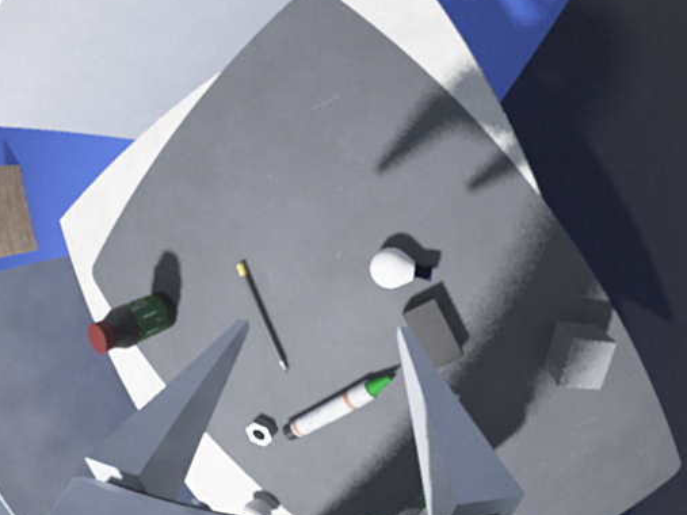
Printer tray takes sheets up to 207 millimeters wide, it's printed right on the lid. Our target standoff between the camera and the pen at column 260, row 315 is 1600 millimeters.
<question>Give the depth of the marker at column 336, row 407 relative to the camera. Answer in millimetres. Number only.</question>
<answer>295</answer>
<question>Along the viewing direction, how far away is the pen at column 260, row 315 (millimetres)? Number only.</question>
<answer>310</answer>
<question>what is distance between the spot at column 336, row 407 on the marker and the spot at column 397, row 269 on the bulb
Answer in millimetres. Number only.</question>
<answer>142</answer>
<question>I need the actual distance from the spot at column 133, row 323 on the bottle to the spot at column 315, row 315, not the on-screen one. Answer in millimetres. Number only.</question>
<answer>174</answer>
